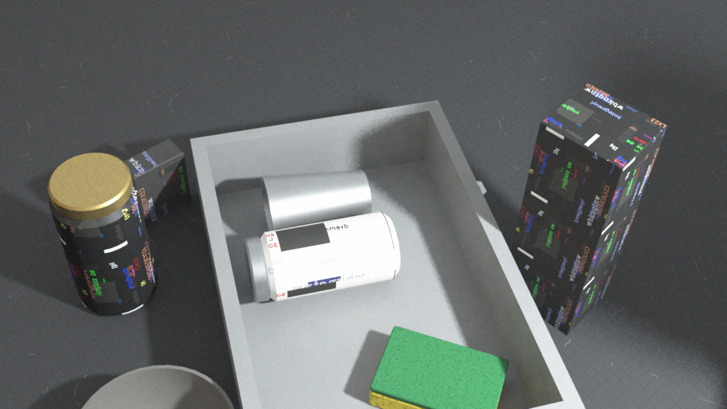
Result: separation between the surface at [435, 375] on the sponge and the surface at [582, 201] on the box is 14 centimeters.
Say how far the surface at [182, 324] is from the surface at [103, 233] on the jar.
Around 10 centimeters.
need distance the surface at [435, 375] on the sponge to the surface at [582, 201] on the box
14 centimeters.
